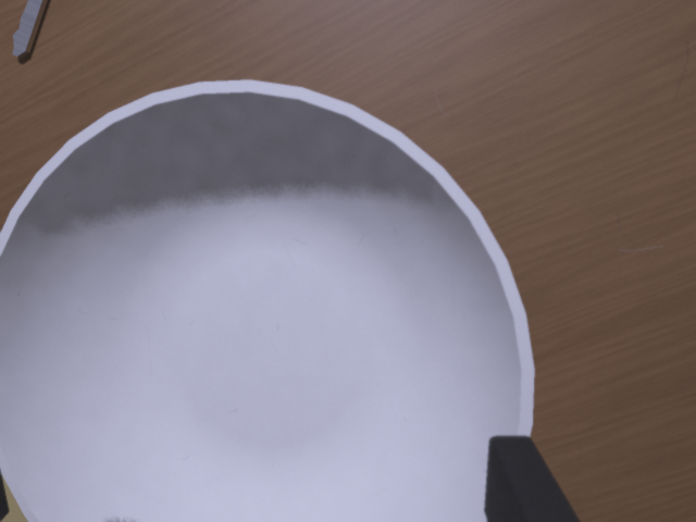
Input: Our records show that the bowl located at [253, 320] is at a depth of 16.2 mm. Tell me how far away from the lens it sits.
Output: Roughly 16.2 cm. The 16.2 mm figure must have the wrong number or unit.
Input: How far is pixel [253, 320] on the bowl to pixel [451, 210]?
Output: ~7.7 cm
